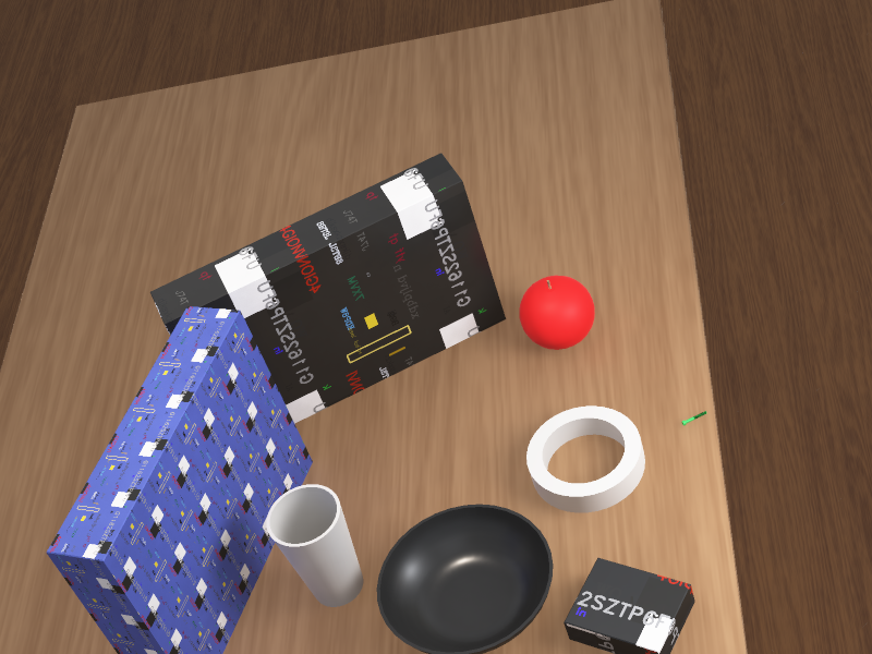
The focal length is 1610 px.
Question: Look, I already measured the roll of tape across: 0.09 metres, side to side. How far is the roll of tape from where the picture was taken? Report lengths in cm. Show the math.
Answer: Actual size ≈ 9.0 cm (from the question)
Endpoints: (532, 477), (640, 441)
Size in the image = √((640 − 532)² + (477 − 441)²) = 114 px
Depth = focal length × actual size / size in the image = 1610 × 9.0 / 114 = 127.1 cm
